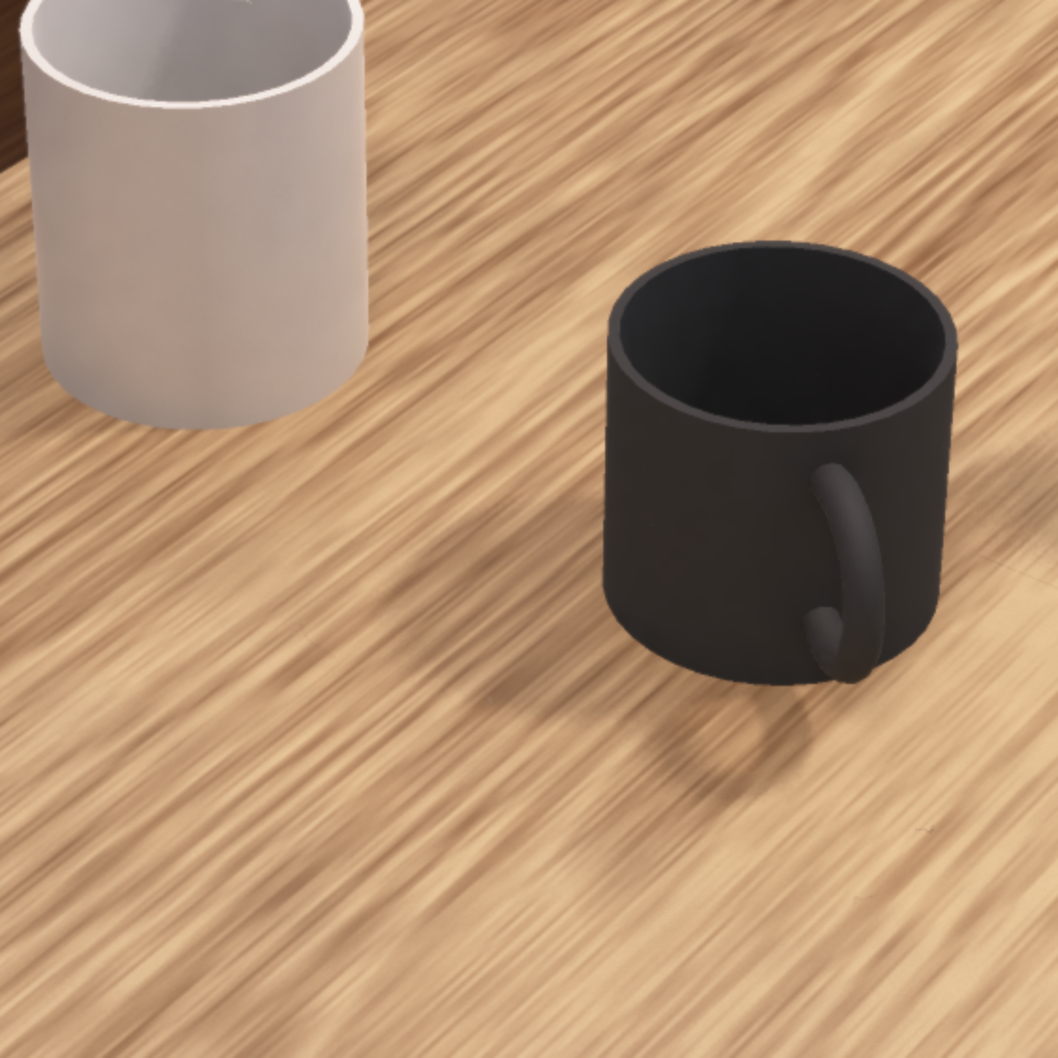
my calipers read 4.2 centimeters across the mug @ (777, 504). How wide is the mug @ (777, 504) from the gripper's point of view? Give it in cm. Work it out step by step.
Physical span = 4.2 cm (your figure)
There's nothing to calculate: the width is 4.2 cm.
